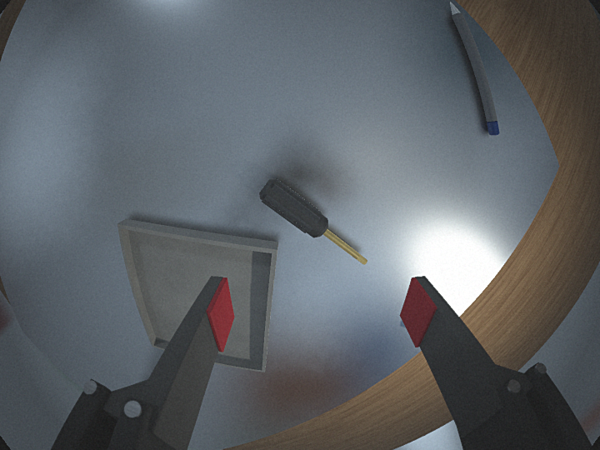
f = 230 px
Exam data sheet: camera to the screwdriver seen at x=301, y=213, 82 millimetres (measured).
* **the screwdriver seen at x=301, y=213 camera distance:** 82 millimetres.
